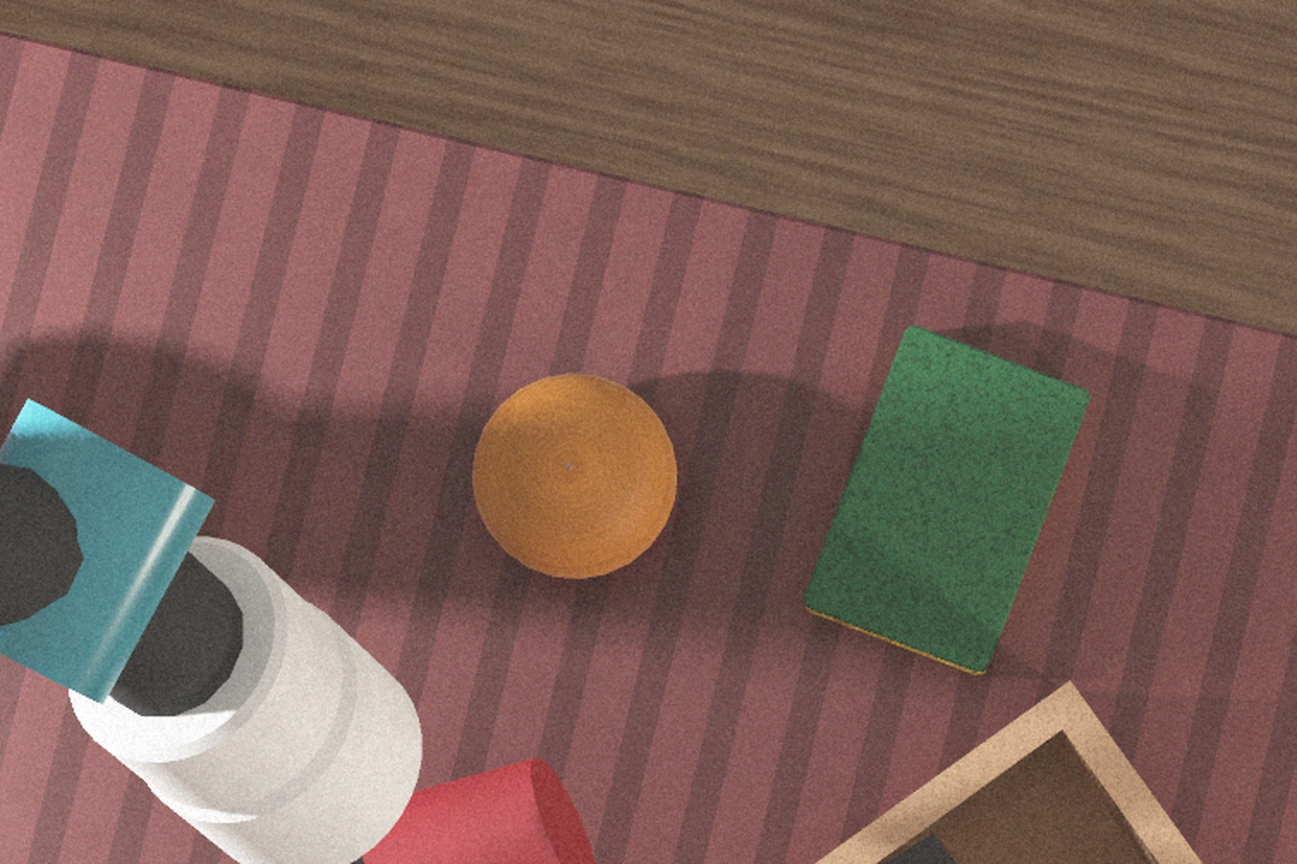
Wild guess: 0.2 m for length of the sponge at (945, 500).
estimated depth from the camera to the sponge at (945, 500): 1.8 m
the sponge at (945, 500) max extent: 0.1 m
